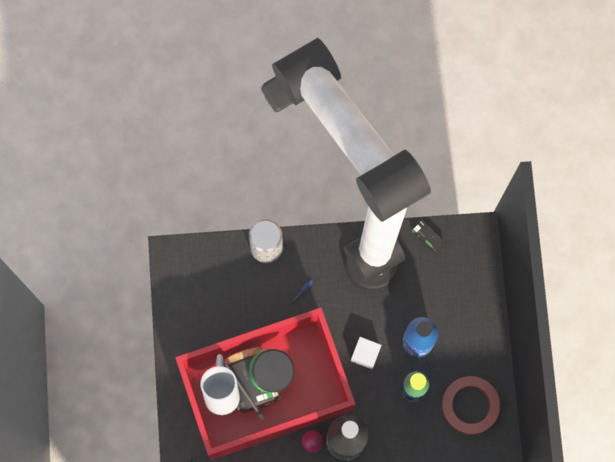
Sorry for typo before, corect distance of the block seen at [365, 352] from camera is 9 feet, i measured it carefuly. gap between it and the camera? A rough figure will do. 9 feet
